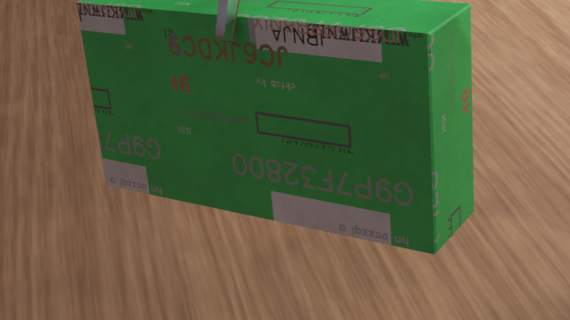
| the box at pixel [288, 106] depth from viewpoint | 418 mm |
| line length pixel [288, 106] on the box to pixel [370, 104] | 38 mm |
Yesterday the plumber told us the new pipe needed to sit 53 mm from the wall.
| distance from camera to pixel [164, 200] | 771 mm |
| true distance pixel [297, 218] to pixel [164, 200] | 346 mm |
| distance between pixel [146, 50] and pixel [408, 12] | 118 mm |
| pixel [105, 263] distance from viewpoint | 706 mm |
